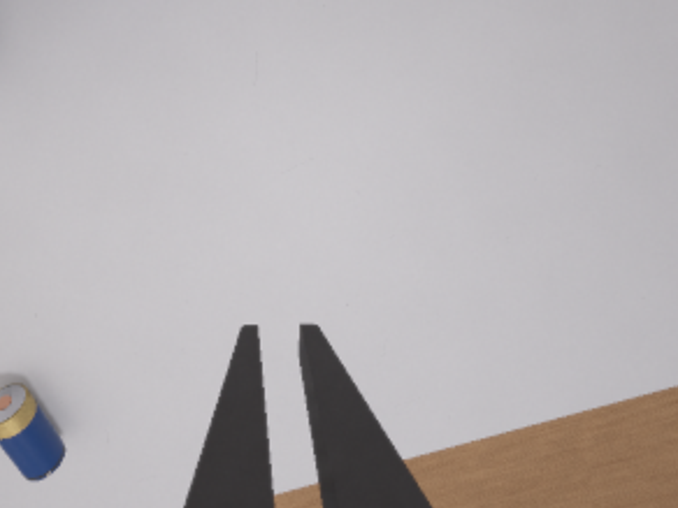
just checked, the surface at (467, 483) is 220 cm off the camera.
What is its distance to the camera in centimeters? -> 220 cm
